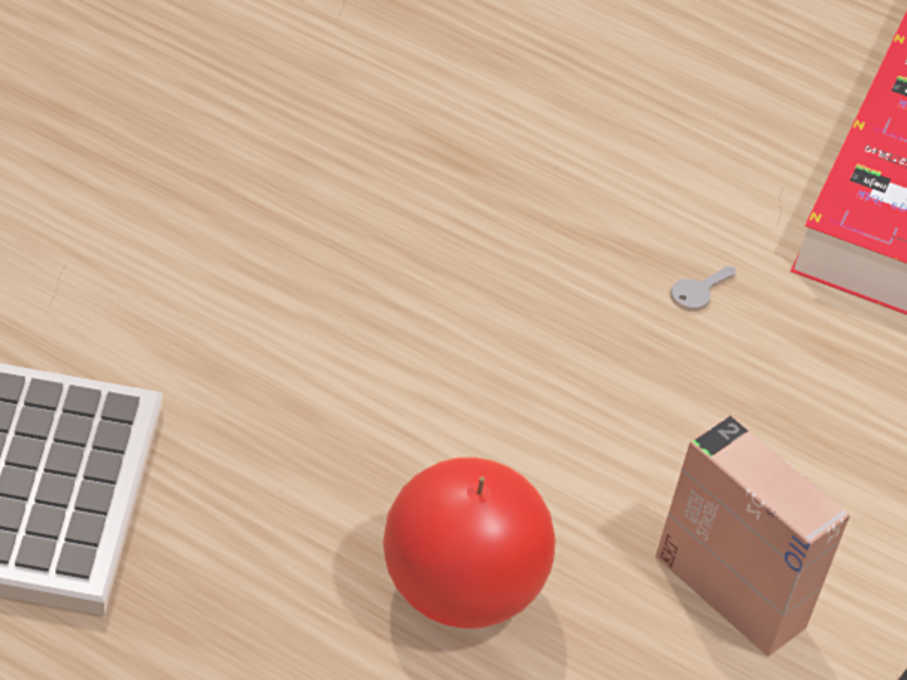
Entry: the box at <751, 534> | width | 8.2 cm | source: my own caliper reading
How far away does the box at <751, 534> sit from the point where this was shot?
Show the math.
Real span = 8.2 cm (from the question)
Edges: (679, 477), (819, 594)
Span in the image = sqrt((819 - 679)**2 + (594 - 477)**2) = 182 px
Focal length ~ 2520 px
Distance = focal length * real span / span in the image = 2520 * 8.2 / 182 = 113.5 cm
